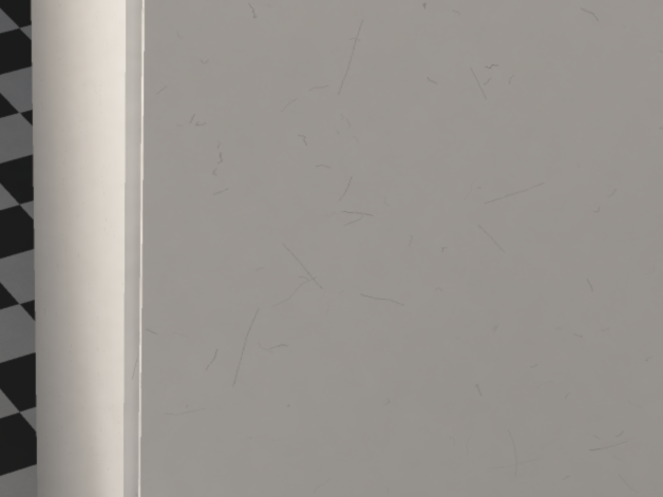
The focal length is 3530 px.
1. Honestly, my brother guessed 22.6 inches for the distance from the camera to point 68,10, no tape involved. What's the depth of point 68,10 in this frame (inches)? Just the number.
28
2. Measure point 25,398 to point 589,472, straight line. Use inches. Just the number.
18.5
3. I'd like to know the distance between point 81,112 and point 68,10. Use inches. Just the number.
1.6
